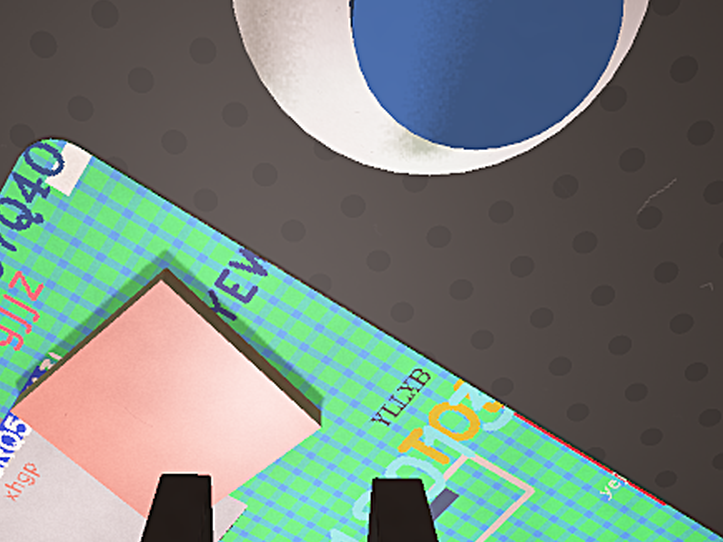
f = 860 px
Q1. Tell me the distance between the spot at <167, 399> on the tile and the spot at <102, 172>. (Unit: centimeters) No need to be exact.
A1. 7 centimetres

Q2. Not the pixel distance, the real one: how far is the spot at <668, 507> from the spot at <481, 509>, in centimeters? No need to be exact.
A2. 6 centimetres

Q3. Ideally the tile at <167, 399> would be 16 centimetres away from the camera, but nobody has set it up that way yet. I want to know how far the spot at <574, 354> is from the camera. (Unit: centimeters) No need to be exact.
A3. 28 centimetres

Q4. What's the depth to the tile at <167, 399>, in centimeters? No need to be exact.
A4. 27 centimetres

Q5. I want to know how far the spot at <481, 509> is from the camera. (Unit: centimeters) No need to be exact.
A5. 30 centimetres

